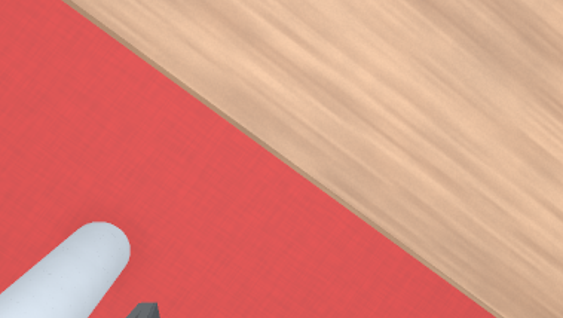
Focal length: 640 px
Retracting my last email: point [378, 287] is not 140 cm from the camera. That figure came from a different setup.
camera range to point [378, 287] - 104 cm
